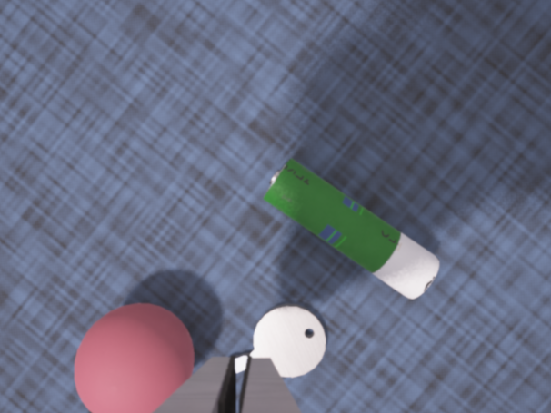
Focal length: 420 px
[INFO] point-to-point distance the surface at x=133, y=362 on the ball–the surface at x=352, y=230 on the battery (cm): 8
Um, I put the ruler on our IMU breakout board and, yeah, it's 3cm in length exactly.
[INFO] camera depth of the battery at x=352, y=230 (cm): 15
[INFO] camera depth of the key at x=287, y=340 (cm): 16
